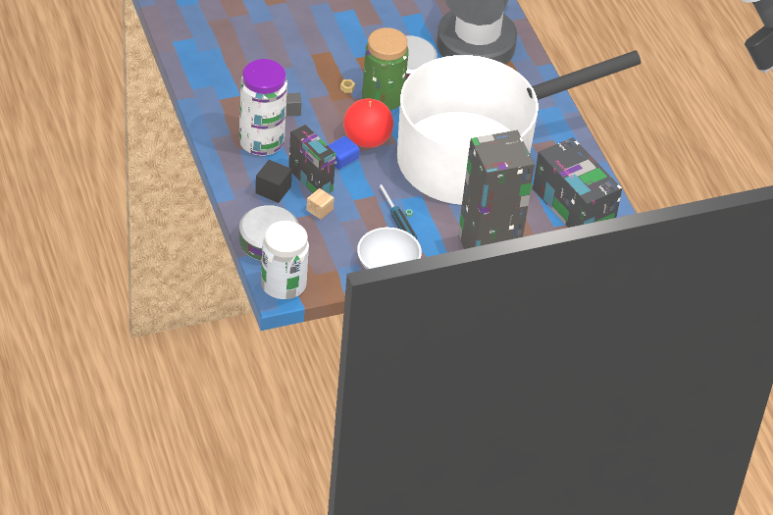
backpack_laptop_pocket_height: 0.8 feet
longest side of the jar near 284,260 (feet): 0.4
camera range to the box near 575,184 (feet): 10.7
